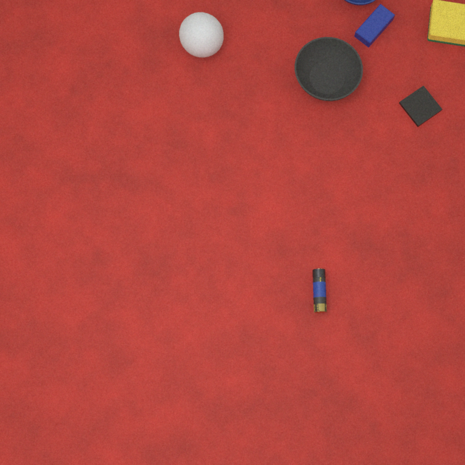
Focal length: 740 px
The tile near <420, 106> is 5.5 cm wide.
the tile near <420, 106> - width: 5.5 cm
